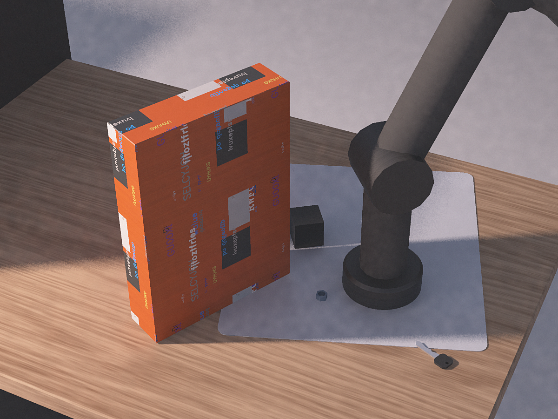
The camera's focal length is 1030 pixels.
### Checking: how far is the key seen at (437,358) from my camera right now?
119.7 cm

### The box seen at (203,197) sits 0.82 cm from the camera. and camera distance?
It looks closer to 115.2 cm, so I'd double-check that 0.82 cm.

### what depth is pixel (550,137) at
322.3 cm

